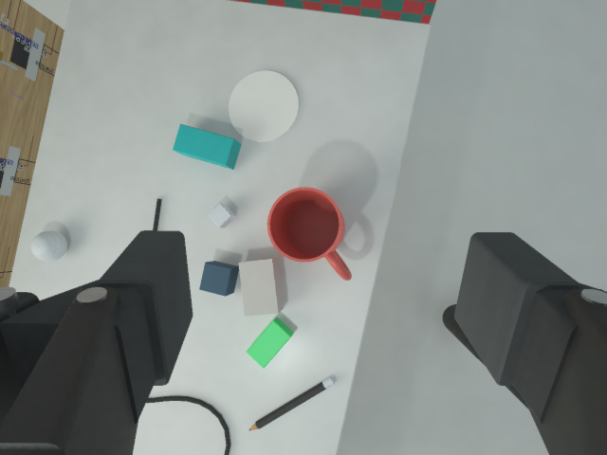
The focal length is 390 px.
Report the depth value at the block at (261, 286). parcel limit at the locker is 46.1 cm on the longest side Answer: The block at (261, 286) is at a depth of 47.4 cm.
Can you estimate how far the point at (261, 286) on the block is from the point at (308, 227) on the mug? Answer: Measured point to point, the point at (308, 227) on the mug and the point at (261, 286) on the block are 9.5 cm apart.
